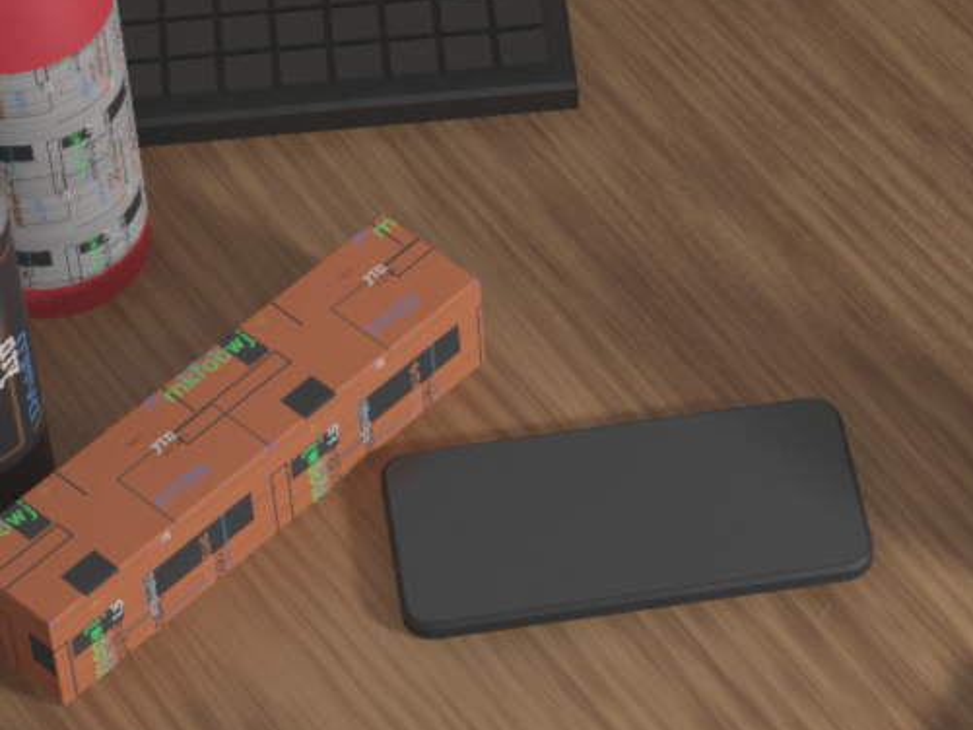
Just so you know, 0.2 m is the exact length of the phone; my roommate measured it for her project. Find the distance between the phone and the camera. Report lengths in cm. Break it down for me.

Physical span ≈ 20.0 cm (your figure)
Opposite edges: (391, 550), (857, 485)
Apparent span = √((857 − 391)² + (550 − 485)²) = 471 px
Focal length ≈ 4450 px
Depth = focal length × physical span / apparent span = 4450 × 20.0 / 471 = 189.0 cm
